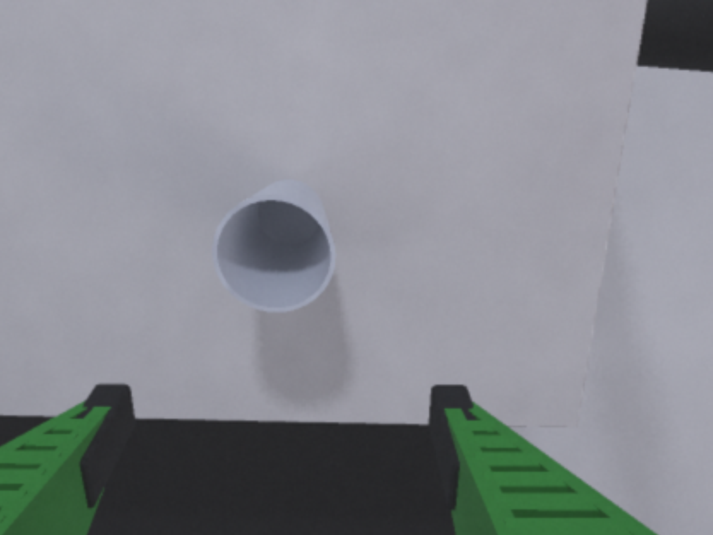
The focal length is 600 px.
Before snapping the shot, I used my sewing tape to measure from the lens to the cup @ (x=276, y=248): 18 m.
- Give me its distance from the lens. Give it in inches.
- I think there's been a mix-up: it looks like 17.9 inches, not 18 m.
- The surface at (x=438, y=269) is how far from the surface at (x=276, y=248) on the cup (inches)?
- about 5.1 inches
